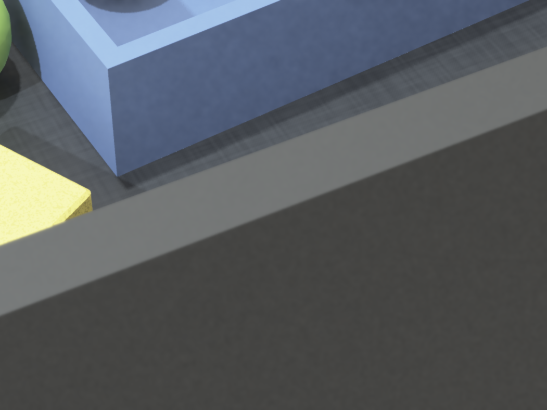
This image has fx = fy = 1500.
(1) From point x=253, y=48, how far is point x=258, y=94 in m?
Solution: 0.035 m
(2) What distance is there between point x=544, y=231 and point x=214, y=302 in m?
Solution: 0.107 m
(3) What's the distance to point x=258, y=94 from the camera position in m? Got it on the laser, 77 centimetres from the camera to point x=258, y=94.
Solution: 0.77 m
